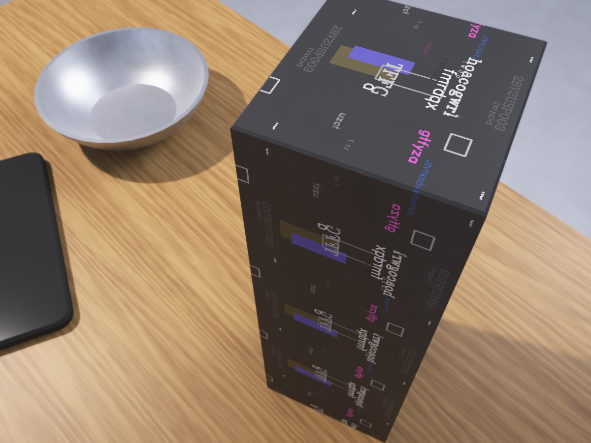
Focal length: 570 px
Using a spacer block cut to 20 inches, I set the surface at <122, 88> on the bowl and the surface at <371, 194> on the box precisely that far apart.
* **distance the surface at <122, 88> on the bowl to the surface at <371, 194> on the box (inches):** 20
